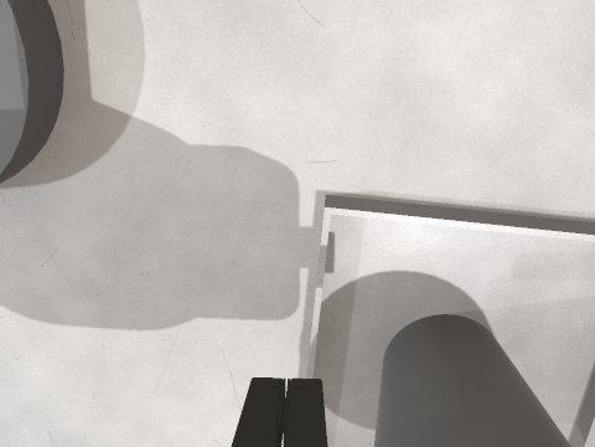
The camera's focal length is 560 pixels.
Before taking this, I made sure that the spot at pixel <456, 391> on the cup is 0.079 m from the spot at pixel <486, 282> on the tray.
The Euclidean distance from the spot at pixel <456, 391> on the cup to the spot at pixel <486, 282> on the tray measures 0.079 m.
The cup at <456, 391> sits 0.225 m from the camera.
